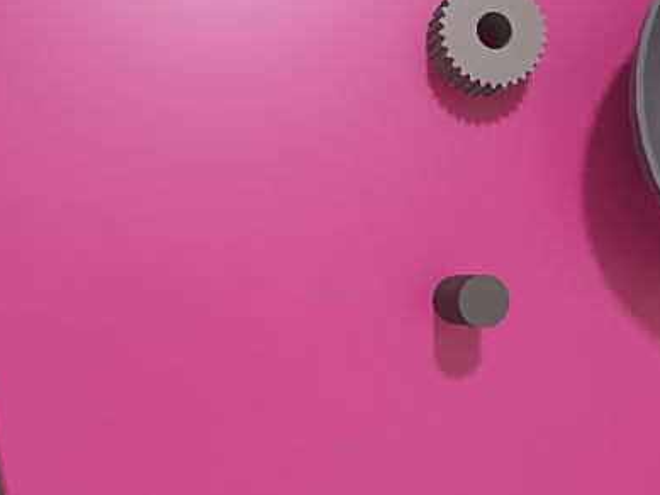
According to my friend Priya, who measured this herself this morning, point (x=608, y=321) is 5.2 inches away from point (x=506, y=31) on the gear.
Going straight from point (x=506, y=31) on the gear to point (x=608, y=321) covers 5.2 inches.
